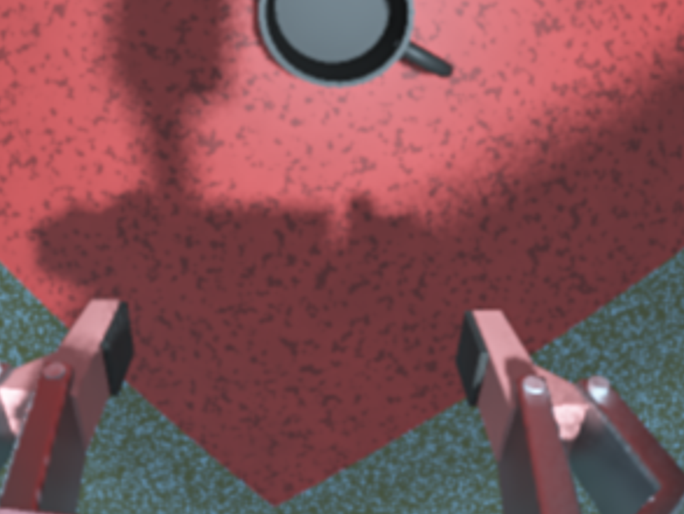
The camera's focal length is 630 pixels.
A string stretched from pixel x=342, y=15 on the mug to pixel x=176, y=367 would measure 29.6 cm.
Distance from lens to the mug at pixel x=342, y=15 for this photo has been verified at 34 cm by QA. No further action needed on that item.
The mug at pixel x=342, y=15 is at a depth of 34 cm.
